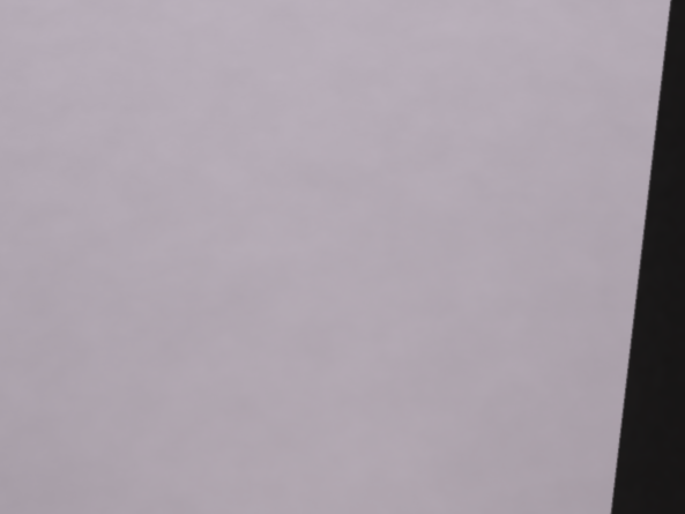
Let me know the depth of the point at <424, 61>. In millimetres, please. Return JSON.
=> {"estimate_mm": 2035}
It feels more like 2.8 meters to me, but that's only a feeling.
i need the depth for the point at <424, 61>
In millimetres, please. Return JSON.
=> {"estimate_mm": 2035}
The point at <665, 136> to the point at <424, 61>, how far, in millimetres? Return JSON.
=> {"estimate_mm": 1735}
